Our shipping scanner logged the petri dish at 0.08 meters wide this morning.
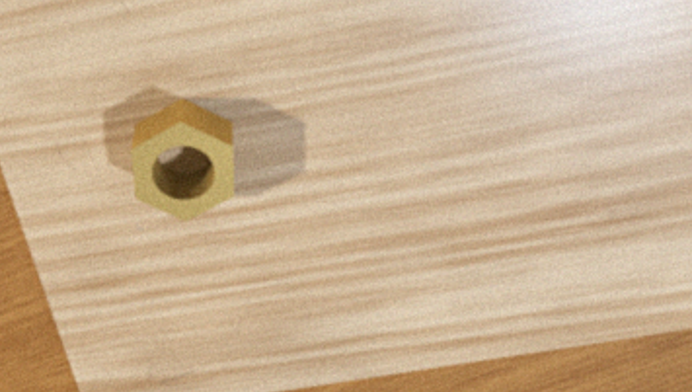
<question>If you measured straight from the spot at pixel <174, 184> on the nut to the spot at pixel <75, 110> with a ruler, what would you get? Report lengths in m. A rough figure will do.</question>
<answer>about 0.04 meters</answer>
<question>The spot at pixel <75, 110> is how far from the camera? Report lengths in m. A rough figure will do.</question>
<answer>about 0.33 meters</answer>
